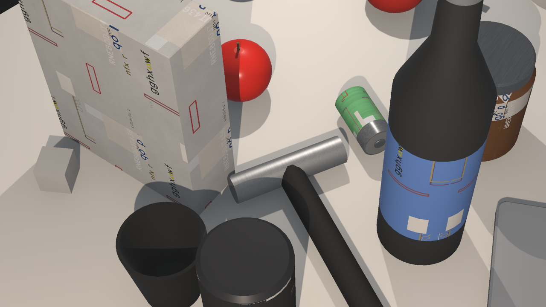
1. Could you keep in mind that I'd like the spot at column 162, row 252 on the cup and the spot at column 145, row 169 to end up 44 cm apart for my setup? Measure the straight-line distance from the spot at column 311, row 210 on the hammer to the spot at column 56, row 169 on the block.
23.5 cm
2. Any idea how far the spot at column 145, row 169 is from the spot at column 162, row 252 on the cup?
8.4 cm
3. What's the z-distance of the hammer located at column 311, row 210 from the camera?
78.8 cm
